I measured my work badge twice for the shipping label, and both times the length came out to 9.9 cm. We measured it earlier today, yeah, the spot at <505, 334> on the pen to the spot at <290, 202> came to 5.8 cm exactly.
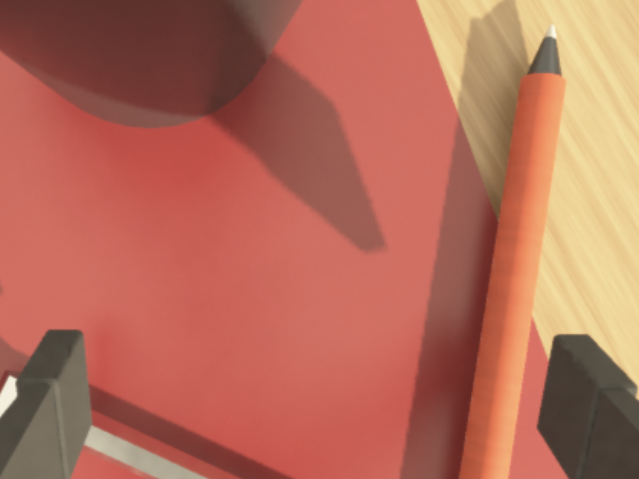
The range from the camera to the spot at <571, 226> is 17.3 cm.
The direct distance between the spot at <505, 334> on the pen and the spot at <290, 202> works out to 5.8 cm.
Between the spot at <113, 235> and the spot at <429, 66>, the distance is 8.8 cm.
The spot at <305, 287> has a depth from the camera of 16.1 cm.
